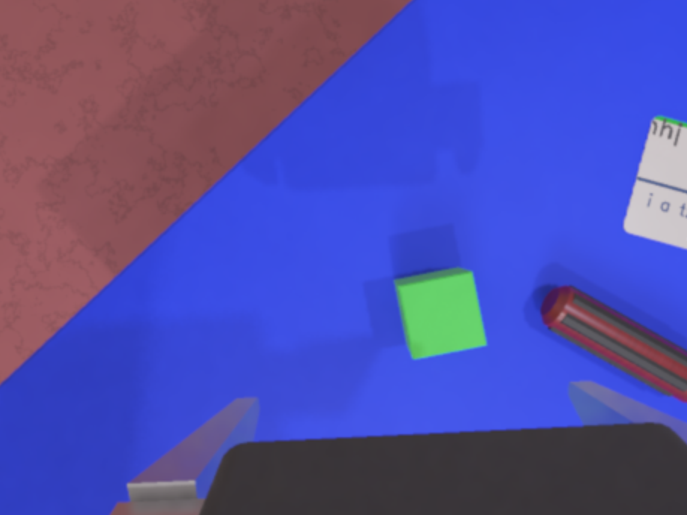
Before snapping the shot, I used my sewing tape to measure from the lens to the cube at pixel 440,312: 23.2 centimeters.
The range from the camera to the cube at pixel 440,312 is 23.2 centimeters.
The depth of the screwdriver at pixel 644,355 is 24 centimeters.
